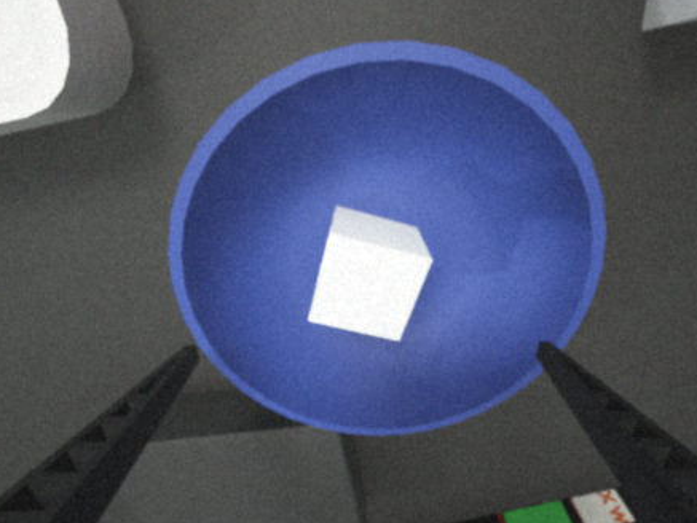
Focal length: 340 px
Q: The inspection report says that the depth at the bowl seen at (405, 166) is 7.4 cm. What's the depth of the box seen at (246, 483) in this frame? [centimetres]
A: 9.8 cm
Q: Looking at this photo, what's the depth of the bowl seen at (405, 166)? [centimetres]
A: 7.4 cm
